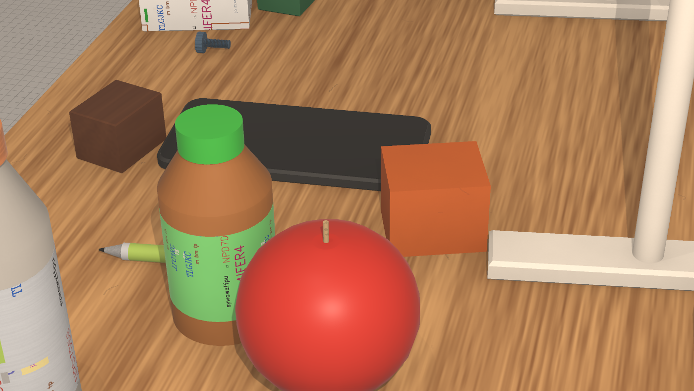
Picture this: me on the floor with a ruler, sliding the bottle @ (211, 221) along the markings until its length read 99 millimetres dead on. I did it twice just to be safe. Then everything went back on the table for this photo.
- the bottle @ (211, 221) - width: 44 millimetres
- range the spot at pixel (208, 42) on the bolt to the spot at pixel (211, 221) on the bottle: 260 millimetres
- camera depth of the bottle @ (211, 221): 460 millimetres
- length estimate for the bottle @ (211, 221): 99 millimetres
